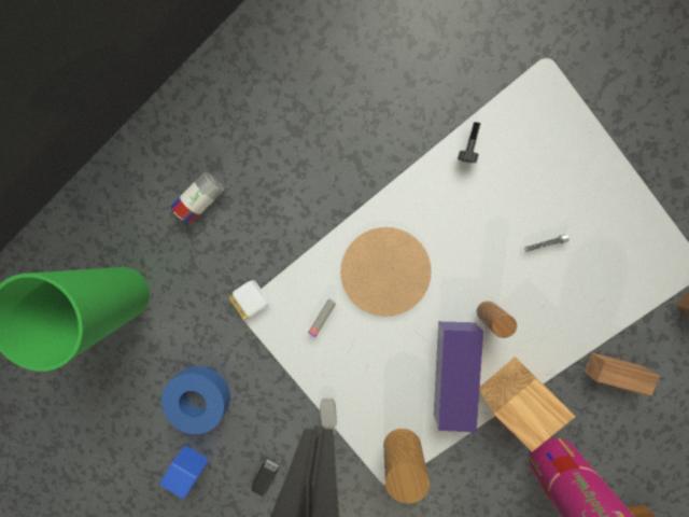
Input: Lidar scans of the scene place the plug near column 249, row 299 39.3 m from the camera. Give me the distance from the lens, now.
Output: 39.3 m can't be right. It looks like about 39.3cm.
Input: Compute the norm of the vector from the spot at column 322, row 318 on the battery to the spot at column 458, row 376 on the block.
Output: Approx. 15cm.
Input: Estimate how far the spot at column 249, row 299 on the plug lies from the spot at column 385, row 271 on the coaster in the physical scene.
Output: Approx. 14.9cm.
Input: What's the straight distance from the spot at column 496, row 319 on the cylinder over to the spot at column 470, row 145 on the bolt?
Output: Approx. 16.6cm.
